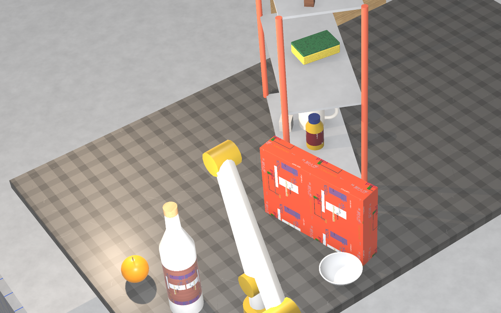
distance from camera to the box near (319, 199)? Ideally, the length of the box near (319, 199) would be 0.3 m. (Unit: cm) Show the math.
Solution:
Physical size ≈ 30.8 cm
Endpoints: (261, 166), (377, 230)
Size in pixels = √((377 - 261)² + (230 - 166)²) = 132 px
Focal length ≈ 1020 px
Depth = focal length · physical size / size in pixels = 1020 · 30.8 / 132 = 238.0 cm
